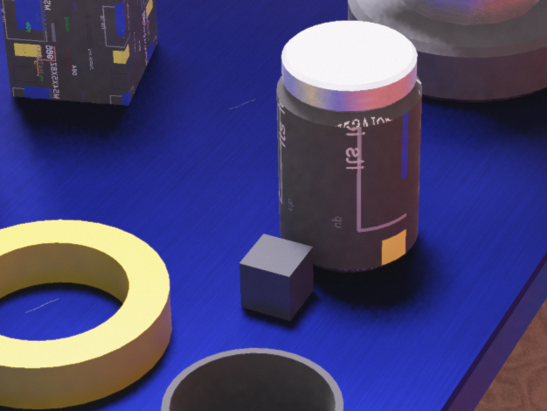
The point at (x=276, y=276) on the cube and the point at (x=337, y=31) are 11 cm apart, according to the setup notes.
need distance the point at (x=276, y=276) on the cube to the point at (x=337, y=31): Straight-line distance, the point at (x=276, y=276) on the cube to the point at (x=337, y=31): 11 cm.
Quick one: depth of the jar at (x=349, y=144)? The scene depth at the jar at (x=349, y=144) is 79.3 cm.
